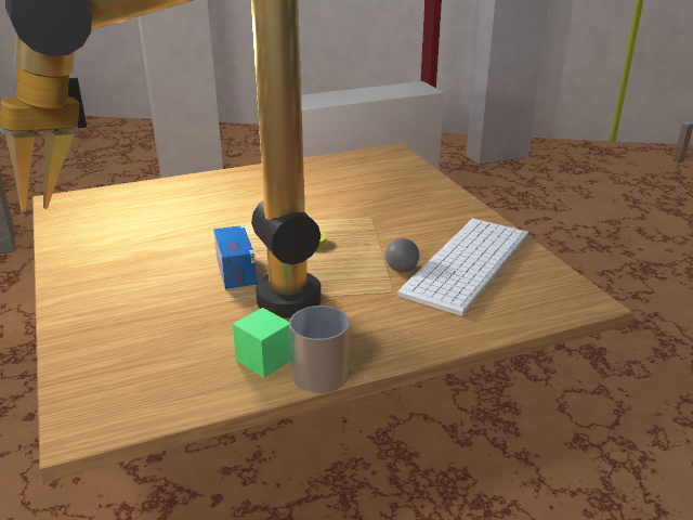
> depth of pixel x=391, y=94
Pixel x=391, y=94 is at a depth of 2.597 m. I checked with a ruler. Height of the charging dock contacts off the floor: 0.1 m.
2.597 m.
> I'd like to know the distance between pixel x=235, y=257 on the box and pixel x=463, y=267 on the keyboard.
Around 0.439 m.
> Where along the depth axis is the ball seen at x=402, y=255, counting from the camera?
Around 1.329 m.
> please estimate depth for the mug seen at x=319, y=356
Around 1.024 m.
